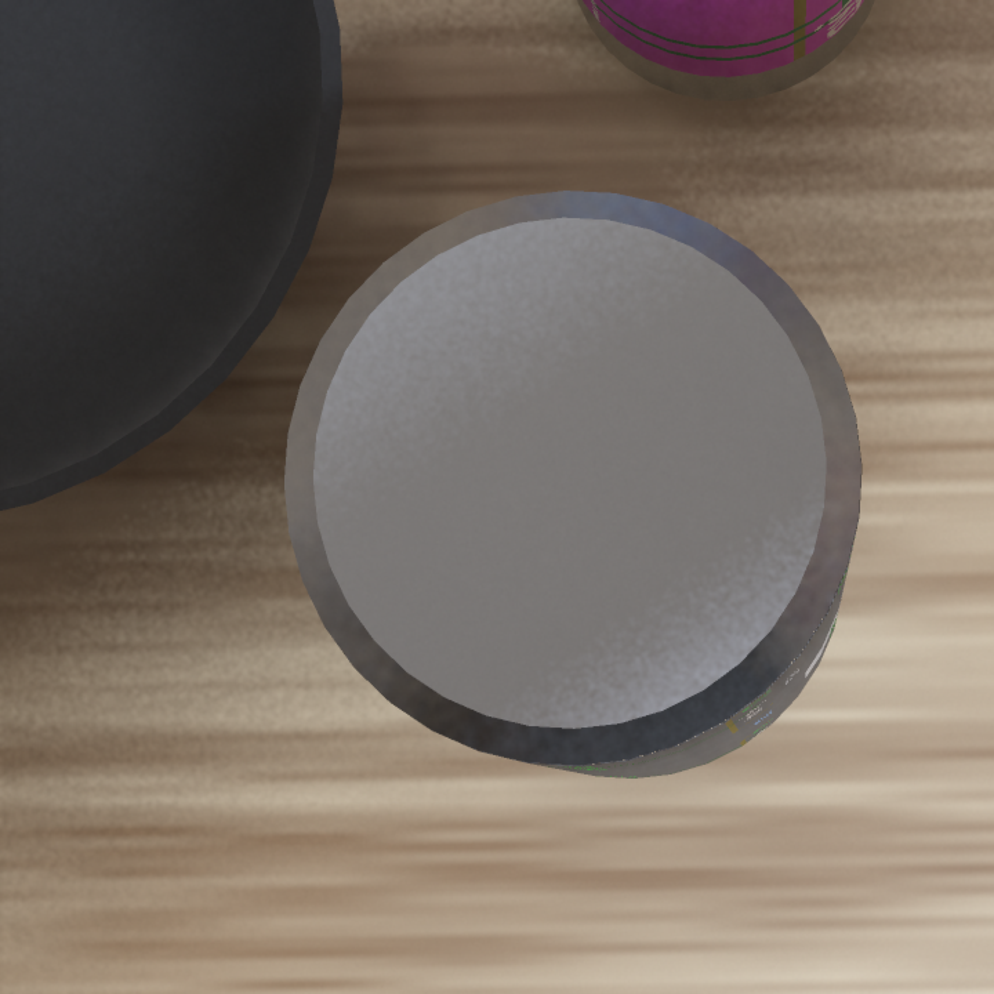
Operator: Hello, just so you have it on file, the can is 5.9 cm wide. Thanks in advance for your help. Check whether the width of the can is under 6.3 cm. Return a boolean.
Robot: True
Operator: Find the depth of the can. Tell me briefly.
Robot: Depth: 28.9 cm.
